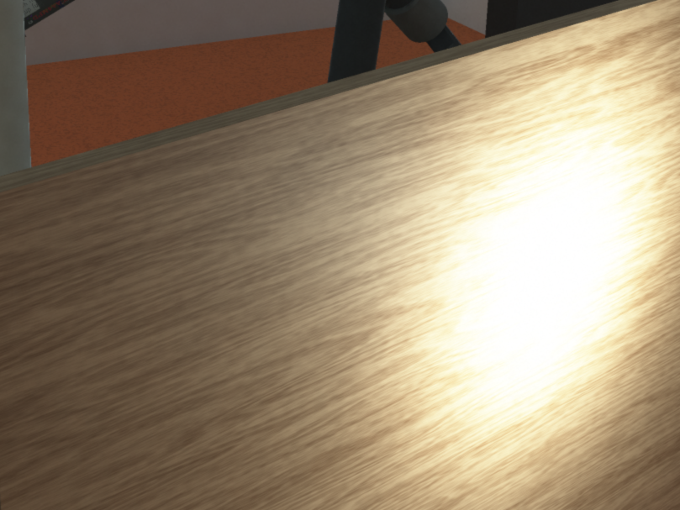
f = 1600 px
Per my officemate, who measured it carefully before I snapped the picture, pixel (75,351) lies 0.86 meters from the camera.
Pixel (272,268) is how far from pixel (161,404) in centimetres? About 10.6cm.
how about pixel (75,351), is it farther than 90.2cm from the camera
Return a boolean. False
